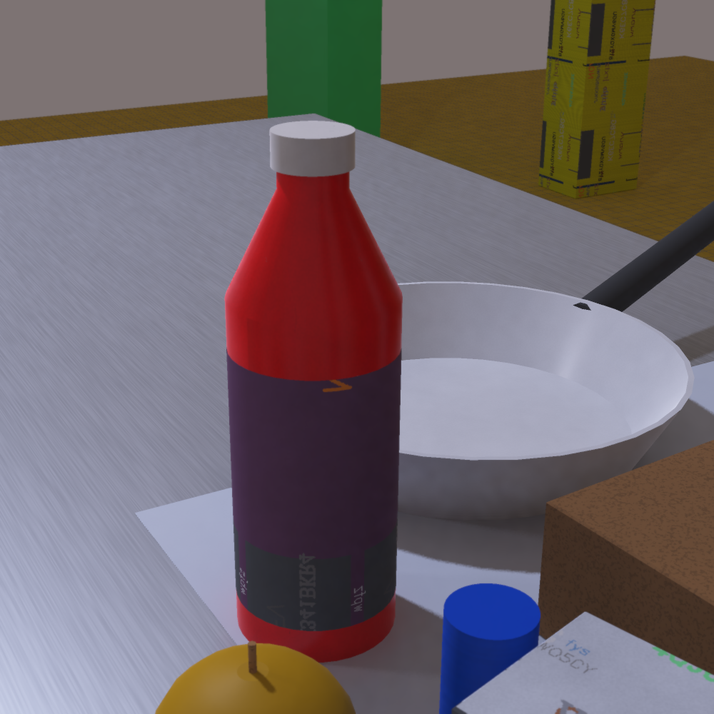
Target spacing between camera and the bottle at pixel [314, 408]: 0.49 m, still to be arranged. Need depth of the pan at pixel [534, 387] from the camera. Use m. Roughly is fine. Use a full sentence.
The pan at pixel [534, 387] is at a depth of 0.69 m.
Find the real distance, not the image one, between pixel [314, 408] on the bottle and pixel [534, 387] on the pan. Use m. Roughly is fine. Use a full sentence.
Measured in 3D, the distance from pixel [314, 408] on the bottle to pixel [534, 387] on the pan is 0.3 m.
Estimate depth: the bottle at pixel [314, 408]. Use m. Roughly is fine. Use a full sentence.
The z-distance from the camera to the bottle at pixel [314, 408] is 0.41 m.
